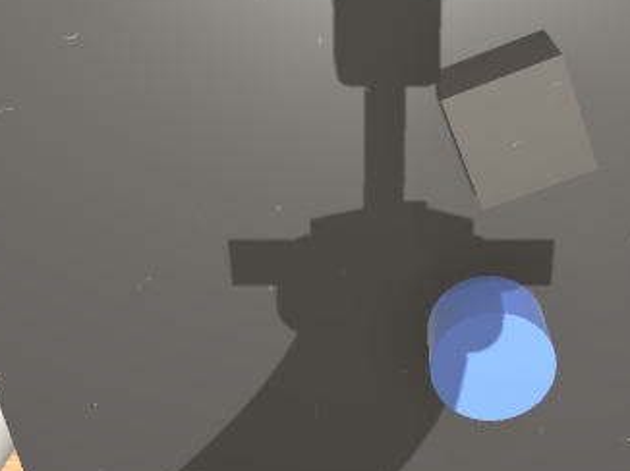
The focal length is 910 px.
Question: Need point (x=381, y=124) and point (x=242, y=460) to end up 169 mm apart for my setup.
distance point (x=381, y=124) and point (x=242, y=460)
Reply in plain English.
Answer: Around 217 mm.

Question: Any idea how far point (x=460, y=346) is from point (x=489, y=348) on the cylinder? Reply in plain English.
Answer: 14 mm

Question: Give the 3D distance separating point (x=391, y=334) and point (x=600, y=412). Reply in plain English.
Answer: My estimate is 128 mm.

